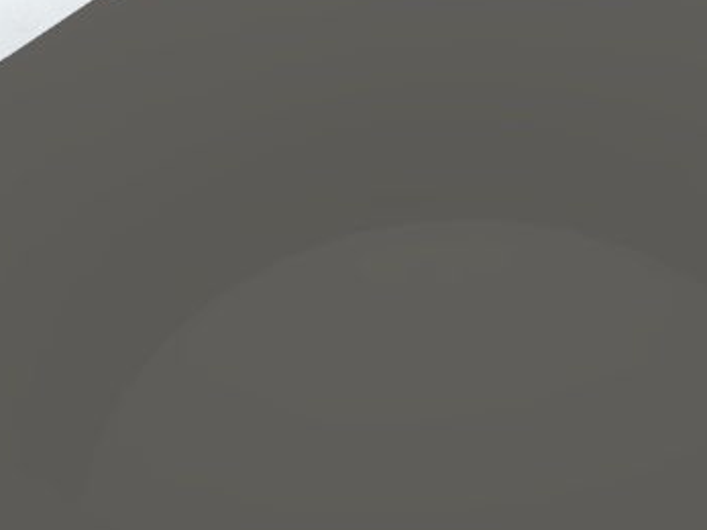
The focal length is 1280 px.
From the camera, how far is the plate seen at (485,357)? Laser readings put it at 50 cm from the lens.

50 cm

